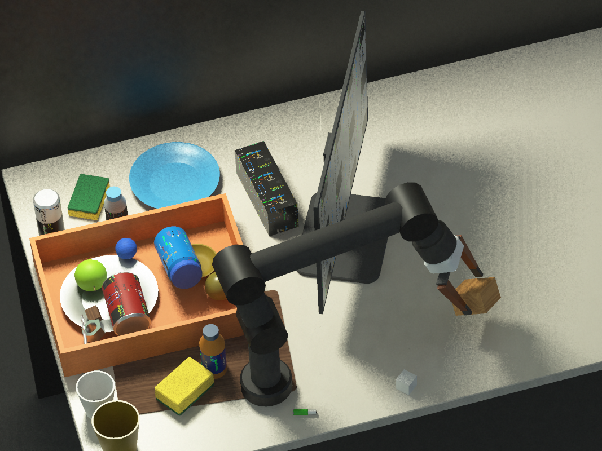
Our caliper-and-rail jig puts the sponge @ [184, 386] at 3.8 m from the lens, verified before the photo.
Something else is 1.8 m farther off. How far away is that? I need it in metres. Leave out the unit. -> 5.6
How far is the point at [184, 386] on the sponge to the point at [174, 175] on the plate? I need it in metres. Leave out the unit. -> 0.4
